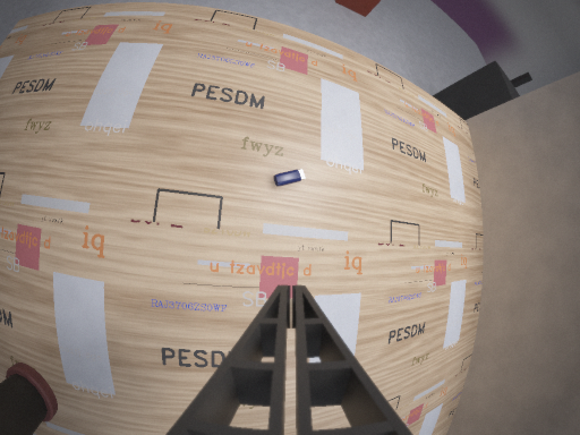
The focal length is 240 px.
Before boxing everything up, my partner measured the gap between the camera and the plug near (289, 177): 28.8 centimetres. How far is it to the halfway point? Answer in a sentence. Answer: That comes to 14.4 centimetres.
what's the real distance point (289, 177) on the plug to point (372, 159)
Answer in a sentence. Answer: The segment joining point (289, 177) on the plug and point (372, 159) has a length of 15.5 centimetres.
